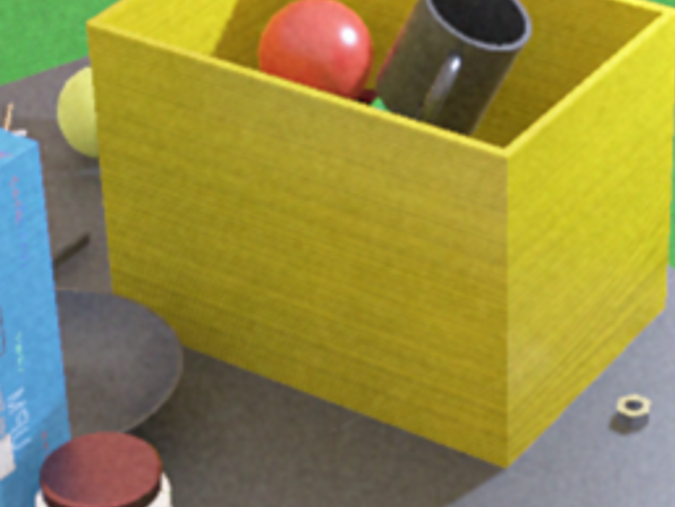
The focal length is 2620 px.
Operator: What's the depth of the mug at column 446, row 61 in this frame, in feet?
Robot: It's 5.1 feet away.
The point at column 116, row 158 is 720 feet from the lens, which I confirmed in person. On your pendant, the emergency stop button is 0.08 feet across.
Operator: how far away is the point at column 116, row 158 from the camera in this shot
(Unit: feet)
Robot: It looks closer to 5.4 feet, so I'd double-check that 720 feet.
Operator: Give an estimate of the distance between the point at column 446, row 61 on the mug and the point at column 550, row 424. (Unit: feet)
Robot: I get 0.8 feet.
